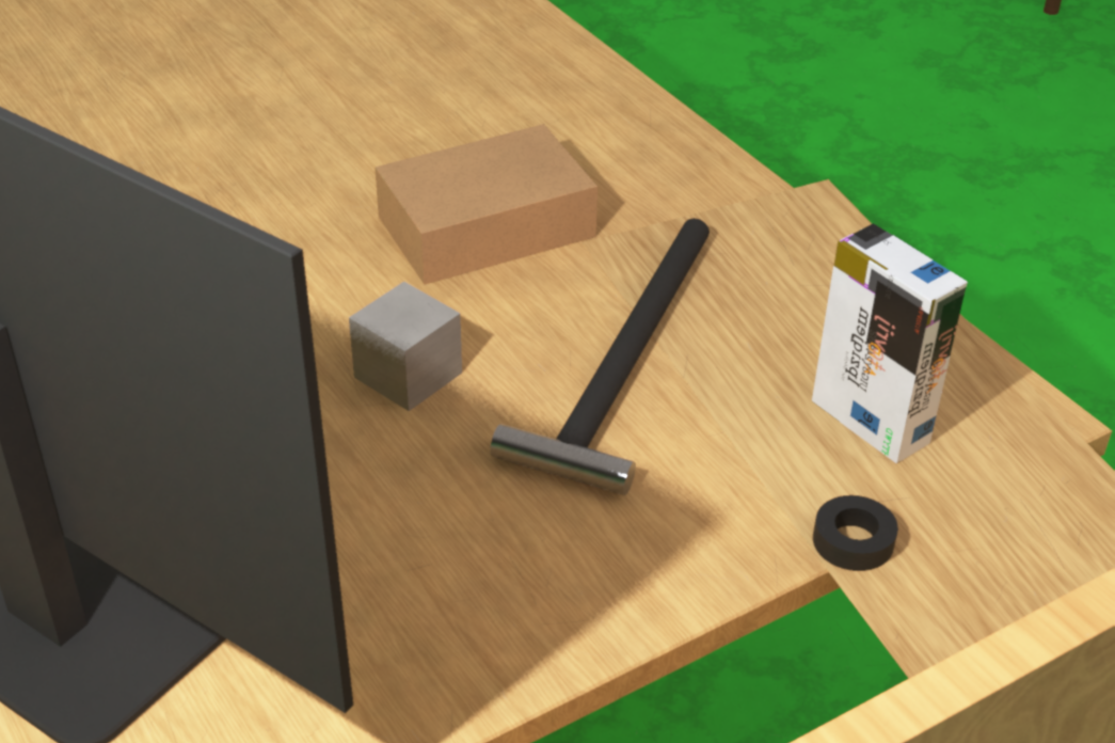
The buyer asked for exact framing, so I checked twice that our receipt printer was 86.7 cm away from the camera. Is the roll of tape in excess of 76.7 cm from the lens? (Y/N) Y
